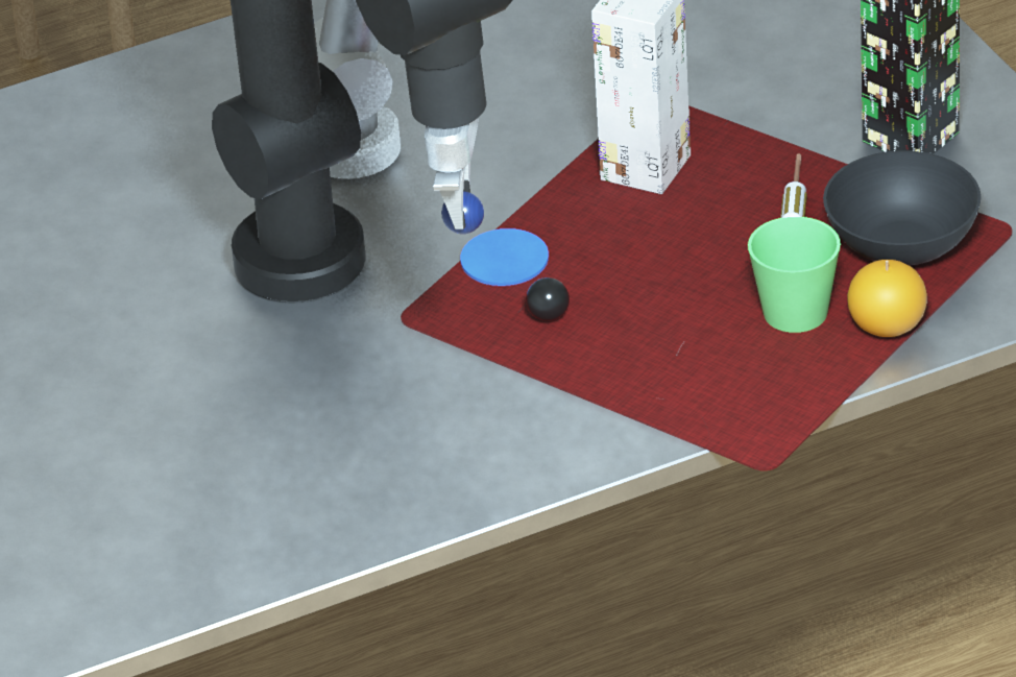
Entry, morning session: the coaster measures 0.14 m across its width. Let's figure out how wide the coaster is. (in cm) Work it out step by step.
Actual span = 14.0 cm (your figure)
So the width is 14.0 cm.
